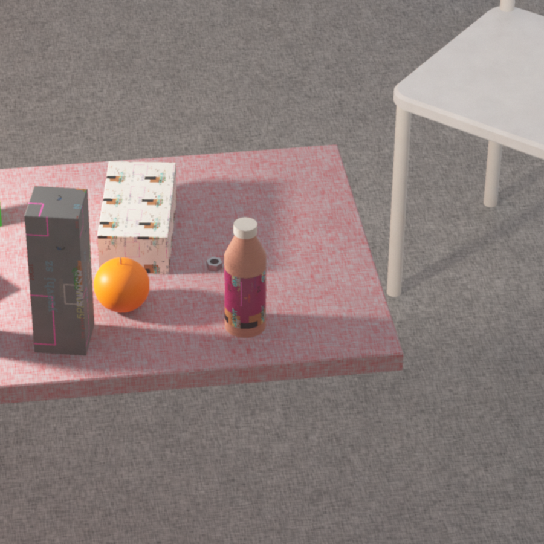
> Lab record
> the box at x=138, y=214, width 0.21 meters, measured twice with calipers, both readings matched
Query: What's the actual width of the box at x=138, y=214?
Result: 0.21 meters
